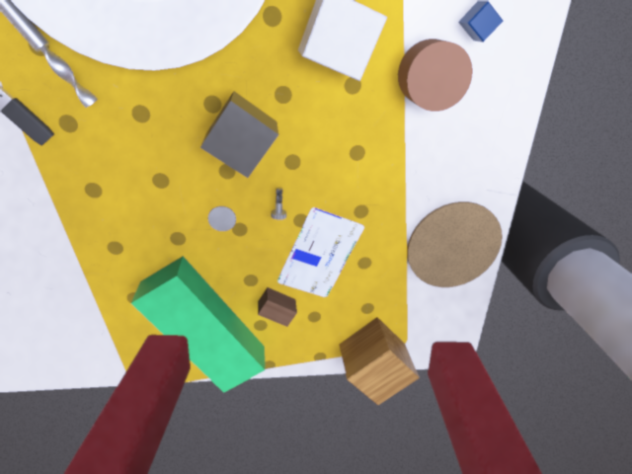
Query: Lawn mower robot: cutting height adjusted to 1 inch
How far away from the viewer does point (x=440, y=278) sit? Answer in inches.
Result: ~17.6 inches.
